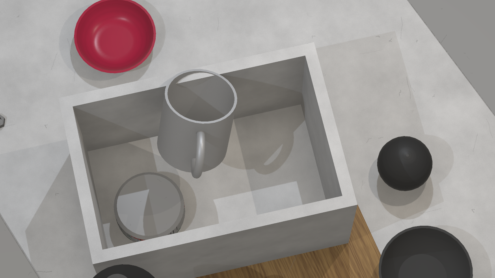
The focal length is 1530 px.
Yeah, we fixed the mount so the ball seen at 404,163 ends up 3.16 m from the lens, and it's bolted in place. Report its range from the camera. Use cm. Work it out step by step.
Distance from the camera = 316.0 cm (your figure)
No estimate is needed, so the answer is 316.0 cm.
